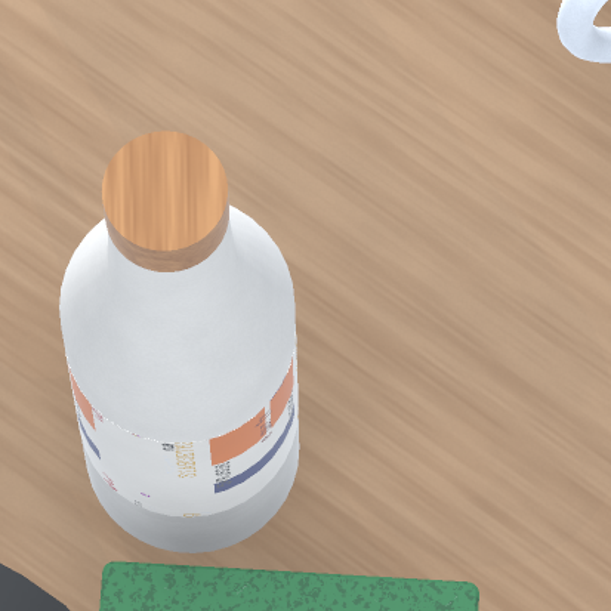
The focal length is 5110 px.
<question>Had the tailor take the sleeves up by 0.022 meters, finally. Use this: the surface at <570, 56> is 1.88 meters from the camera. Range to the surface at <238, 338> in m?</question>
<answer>~1.64 meters</answer>
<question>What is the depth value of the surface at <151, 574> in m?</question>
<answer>~1.77 meters</answer>
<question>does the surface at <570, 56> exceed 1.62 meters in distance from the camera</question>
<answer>Yes</answer>
